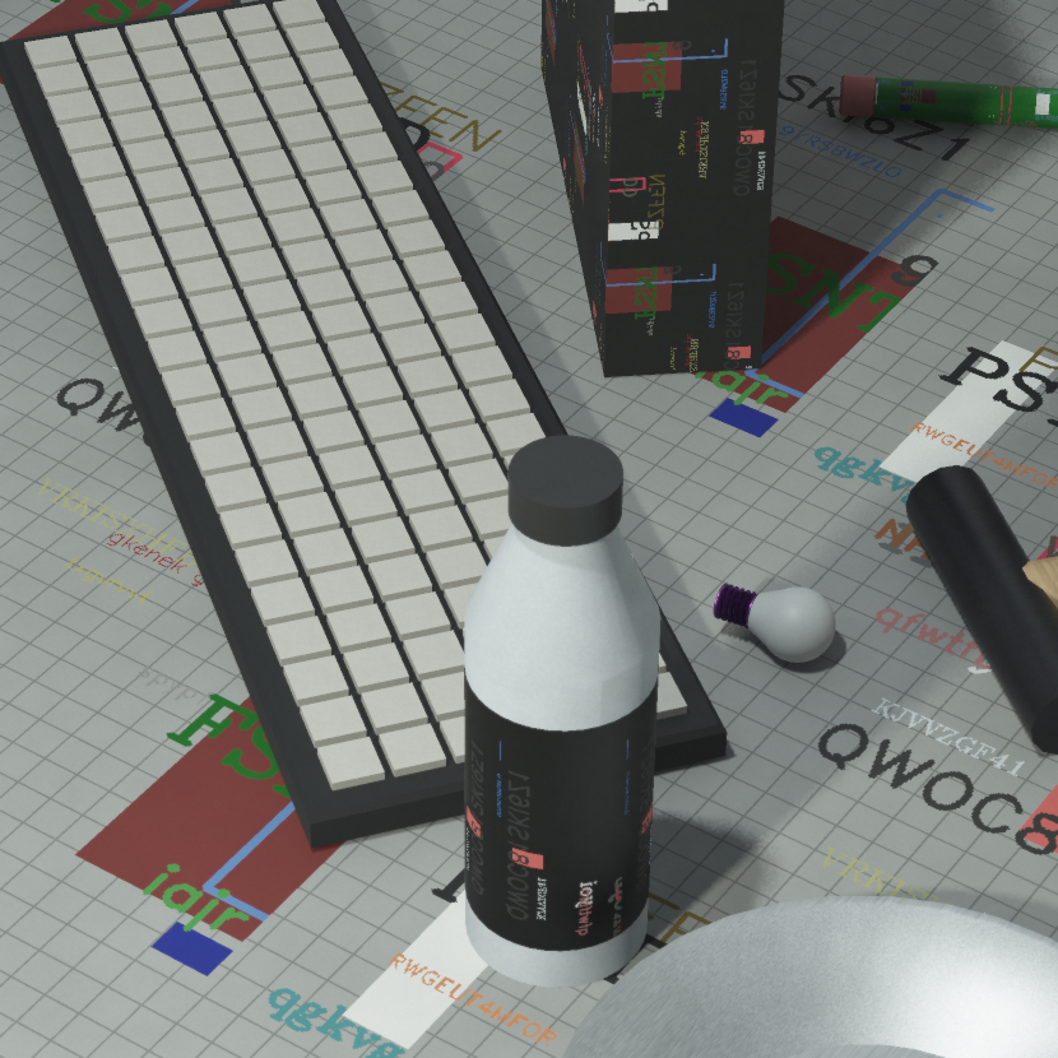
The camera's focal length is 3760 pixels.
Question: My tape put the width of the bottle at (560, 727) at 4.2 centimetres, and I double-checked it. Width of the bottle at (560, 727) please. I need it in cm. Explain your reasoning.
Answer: Actual span ≈ 4.2 cm (from the question)
There's nothing to calculate: the width is 4.2 cm.
